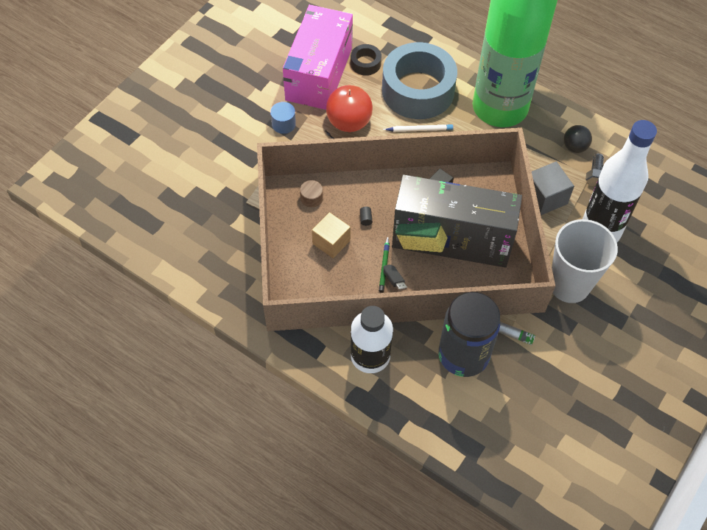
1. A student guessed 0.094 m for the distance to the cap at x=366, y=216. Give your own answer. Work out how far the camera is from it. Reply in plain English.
1.367 m from the camera.
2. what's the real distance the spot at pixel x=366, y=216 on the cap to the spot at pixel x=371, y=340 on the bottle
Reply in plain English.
approx 0.237 m
